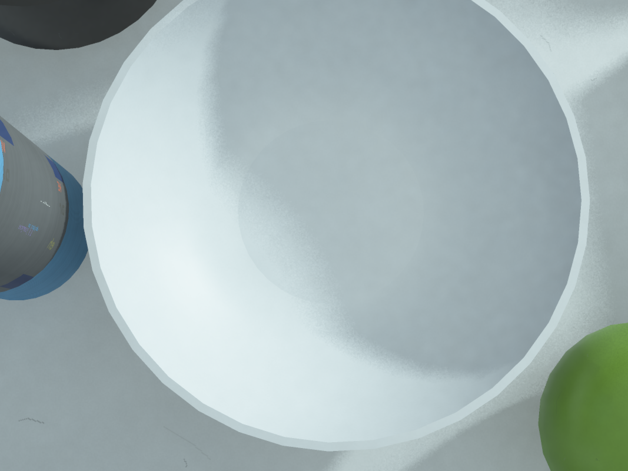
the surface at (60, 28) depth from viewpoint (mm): 354
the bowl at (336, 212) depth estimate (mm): 367
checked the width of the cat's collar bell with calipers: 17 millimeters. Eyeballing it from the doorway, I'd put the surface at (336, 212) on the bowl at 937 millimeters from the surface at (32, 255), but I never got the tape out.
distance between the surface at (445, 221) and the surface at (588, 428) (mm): 101
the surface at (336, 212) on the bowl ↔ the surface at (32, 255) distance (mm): 122
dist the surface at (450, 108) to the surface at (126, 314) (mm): 151
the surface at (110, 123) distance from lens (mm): 329
